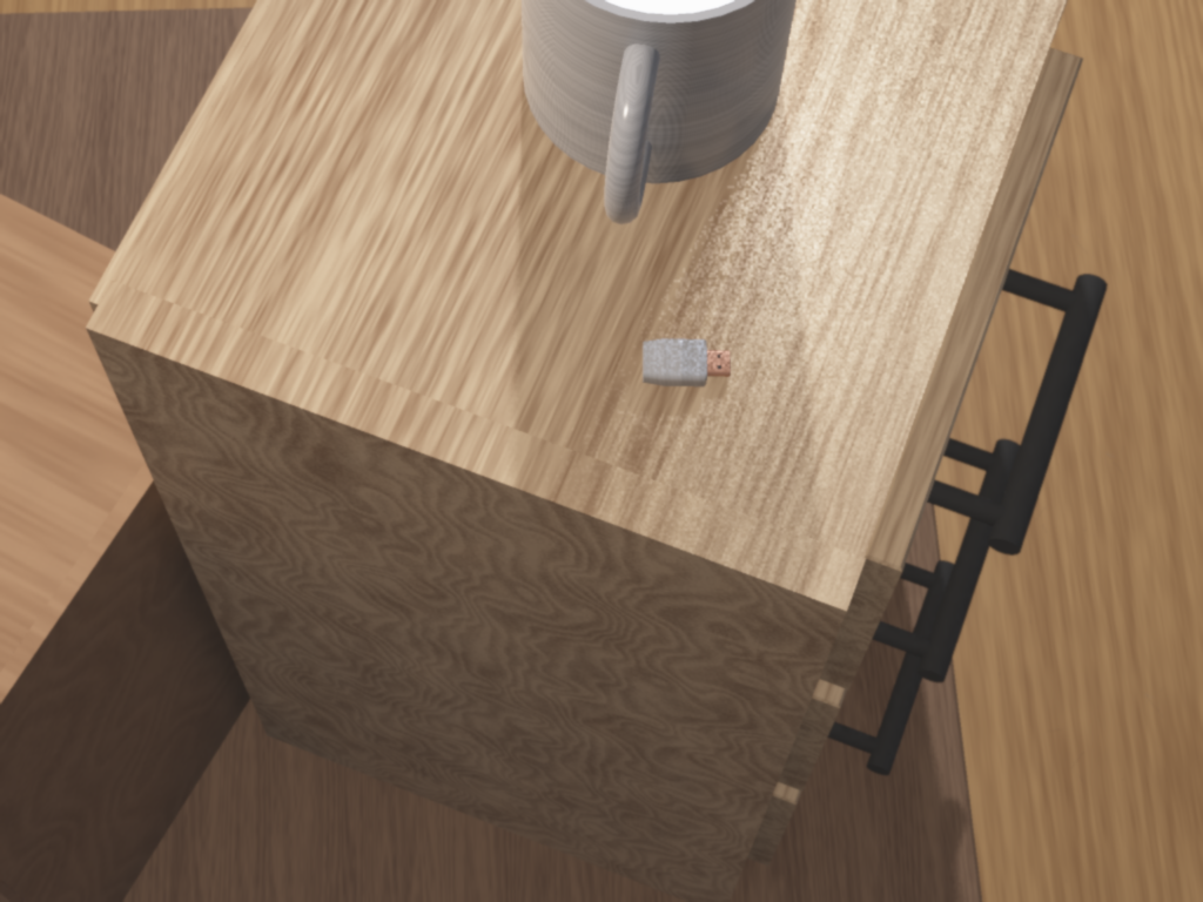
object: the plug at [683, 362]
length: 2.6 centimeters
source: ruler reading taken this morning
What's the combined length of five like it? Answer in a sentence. Going by the figure you gave, it's 13 centimeters.
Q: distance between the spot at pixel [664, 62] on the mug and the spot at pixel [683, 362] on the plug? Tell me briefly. Straight line: 8.8 centimeters.
